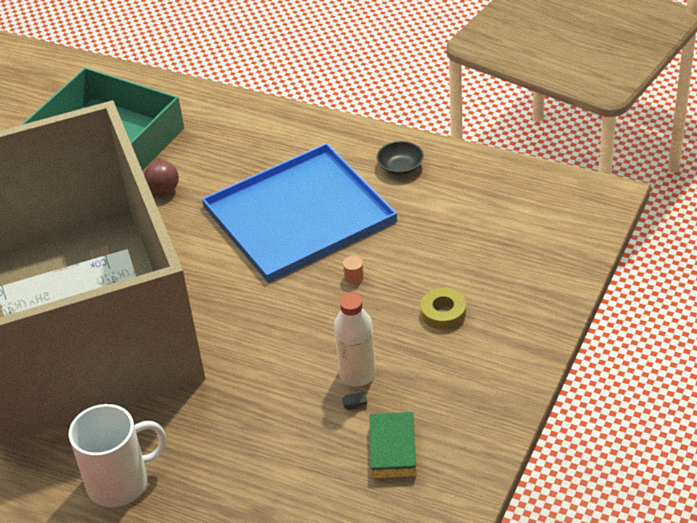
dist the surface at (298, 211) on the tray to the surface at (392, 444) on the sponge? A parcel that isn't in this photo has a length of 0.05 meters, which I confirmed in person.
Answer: 0.52 meters.
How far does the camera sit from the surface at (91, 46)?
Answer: 4.02 meters.
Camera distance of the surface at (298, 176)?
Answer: 2.36 meters.
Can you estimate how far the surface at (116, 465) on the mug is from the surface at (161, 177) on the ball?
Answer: 0.61 meters.
